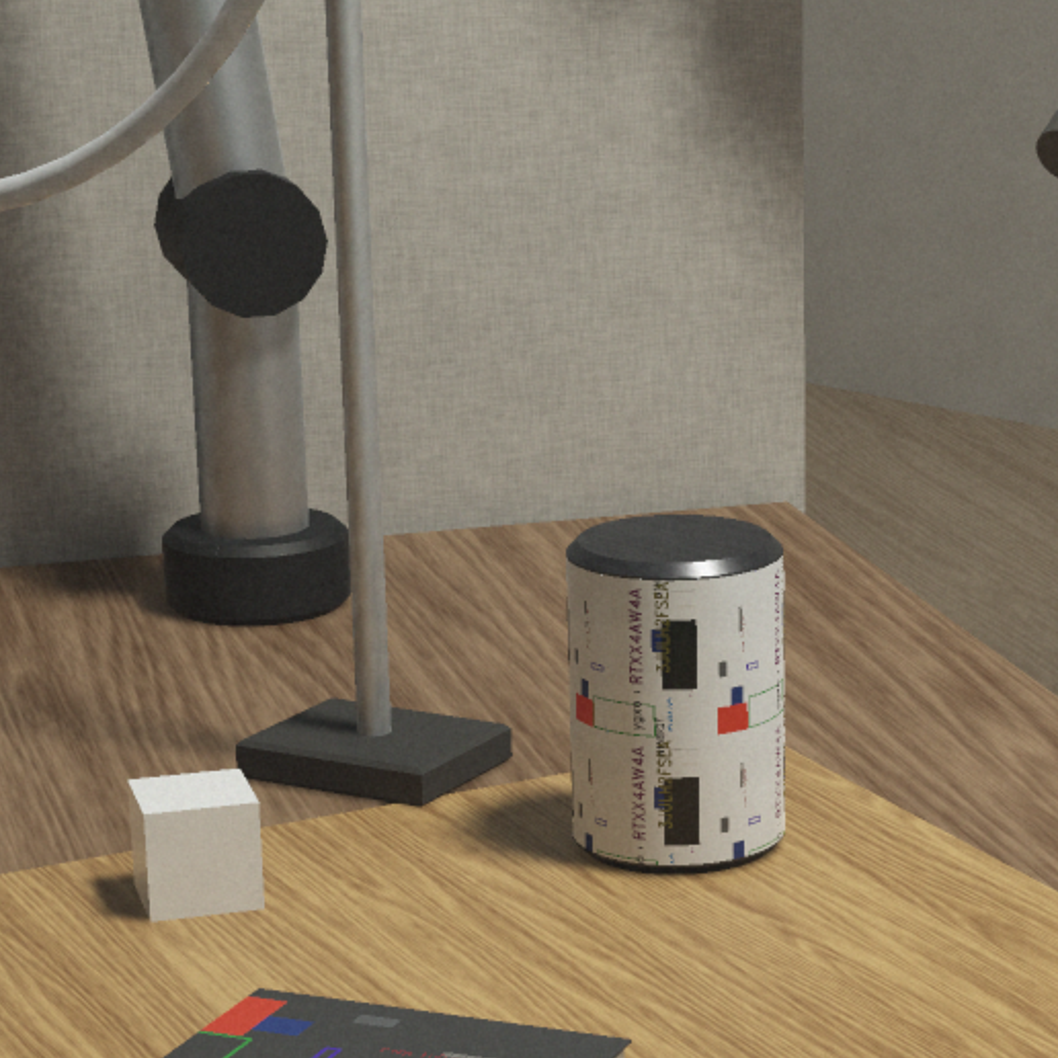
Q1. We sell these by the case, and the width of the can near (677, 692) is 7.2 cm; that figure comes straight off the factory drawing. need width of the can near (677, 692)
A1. 7.2 cm

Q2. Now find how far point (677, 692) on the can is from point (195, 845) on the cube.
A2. 16.5 cm

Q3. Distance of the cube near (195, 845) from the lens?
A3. 115.6 cm

